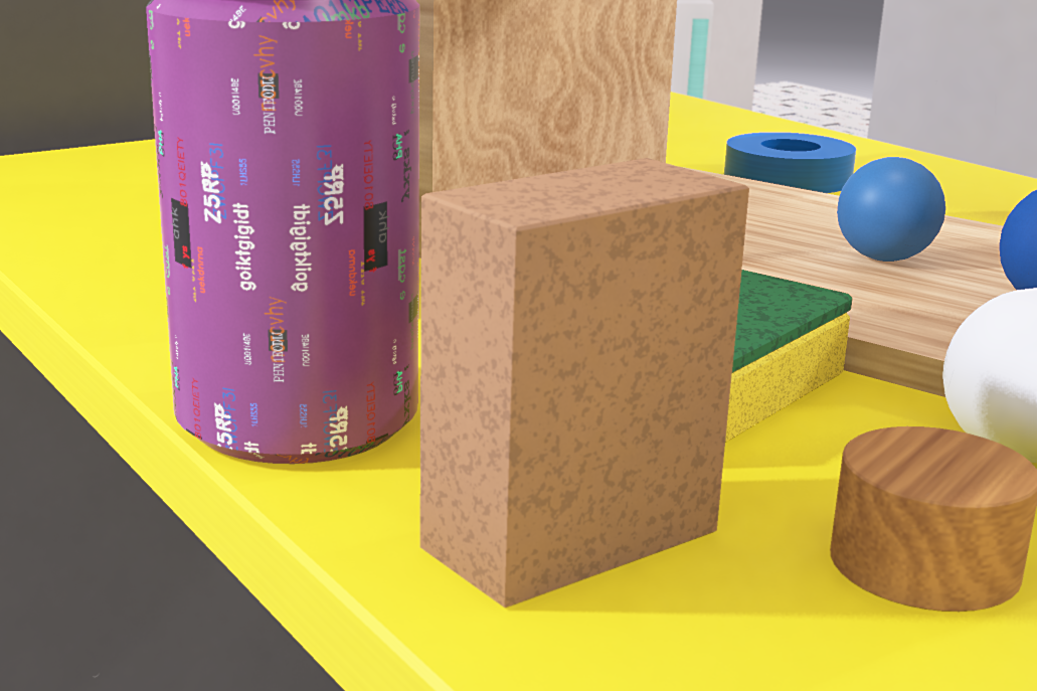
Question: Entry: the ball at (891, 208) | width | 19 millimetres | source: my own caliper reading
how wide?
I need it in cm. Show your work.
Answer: Real size = 1.9 cm (from the question)
No estimate is needed, so the answer is 1.9 cm.
